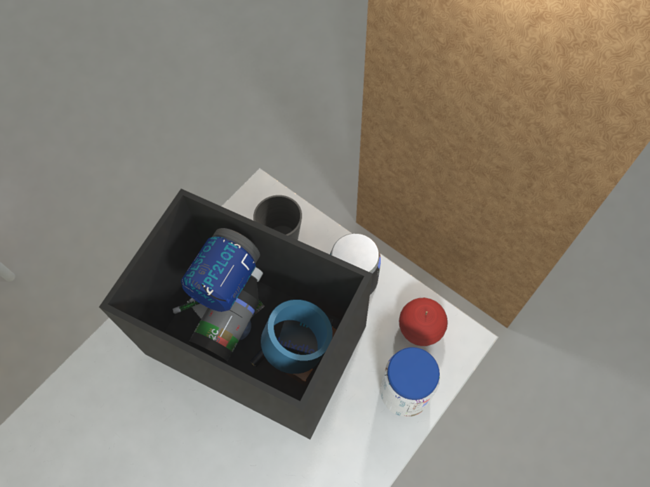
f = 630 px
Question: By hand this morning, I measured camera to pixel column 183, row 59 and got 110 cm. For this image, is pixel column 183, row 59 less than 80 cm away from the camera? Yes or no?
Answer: No.

